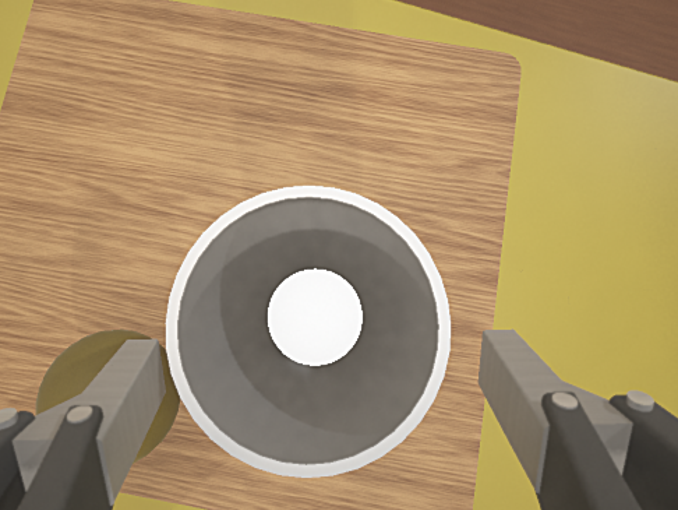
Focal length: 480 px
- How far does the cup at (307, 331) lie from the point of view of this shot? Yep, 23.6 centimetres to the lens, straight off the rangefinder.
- 23.6 centimetres
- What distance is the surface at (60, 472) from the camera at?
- 8.2 centimetres
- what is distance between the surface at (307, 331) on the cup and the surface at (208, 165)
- 10 centimetres
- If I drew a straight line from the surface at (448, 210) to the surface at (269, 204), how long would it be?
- 14 centimetres
